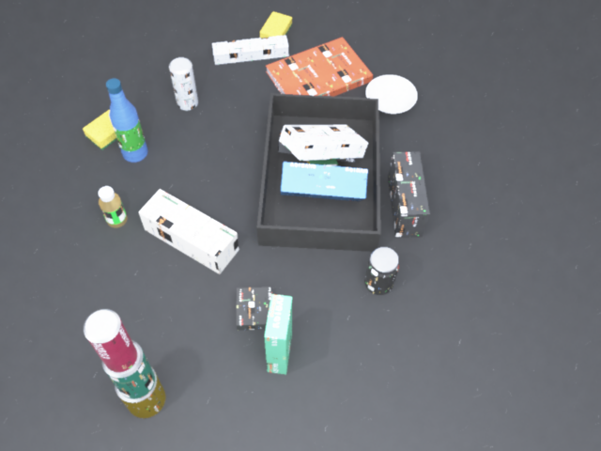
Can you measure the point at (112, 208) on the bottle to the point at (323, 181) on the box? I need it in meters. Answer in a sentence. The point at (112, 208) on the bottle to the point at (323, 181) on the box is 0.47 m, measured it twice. The segment joining the point at (112, 208) on the bottle and the point at (323, 181) on the box has a length of 0.47 m.
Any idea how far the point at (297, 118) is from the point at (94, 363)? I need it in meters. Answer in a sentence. A string stretched from the point at (297, 118) to the point at (94, 363) would measure 0.77 m.
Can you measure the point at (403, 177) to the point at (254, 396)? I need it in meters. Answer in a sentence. The direct distance between the point at (403, 177) and the point at (254, 396) works out to 0.58 m.
